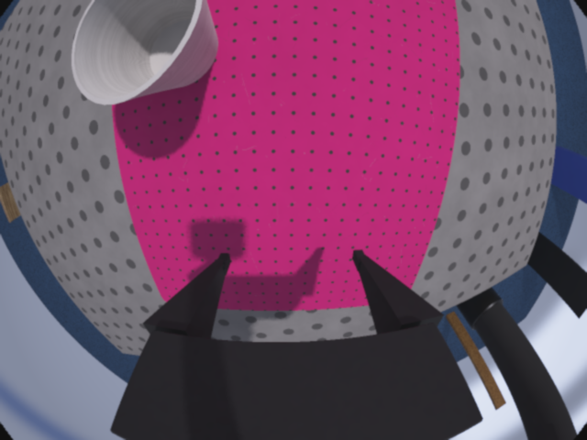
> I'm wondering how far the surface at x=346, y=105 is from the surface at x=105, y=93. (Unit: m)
In the real scene, the surface at x=105, y=93 and the surface at x=346, y=105 are separated by 0.17 metres, point to point.
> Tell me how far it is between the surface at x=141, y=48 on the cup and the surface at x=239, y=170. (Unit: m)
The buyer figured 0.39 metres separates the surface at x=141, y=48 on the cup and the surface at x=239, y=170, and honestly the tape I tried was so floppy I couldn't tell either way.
From the surface at x=141, y=48 on the cup to the surface at x=239, y=170 it is 0.14 metres.
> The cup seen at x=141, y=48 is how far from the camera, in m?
The camera sees the cup seen at x=141, y=48 at a depth of 0.11 metres.
